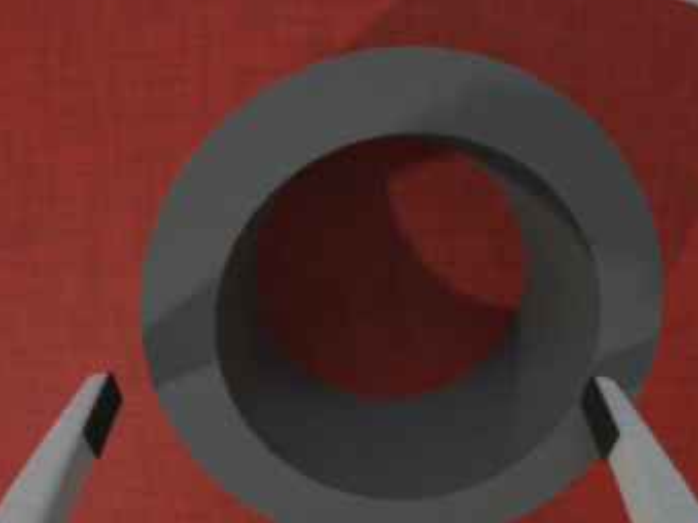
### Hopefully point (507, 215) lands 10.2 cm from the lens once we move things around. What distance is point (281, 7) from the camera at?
12.6 cm

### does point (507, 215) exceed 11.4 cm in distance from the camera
yes

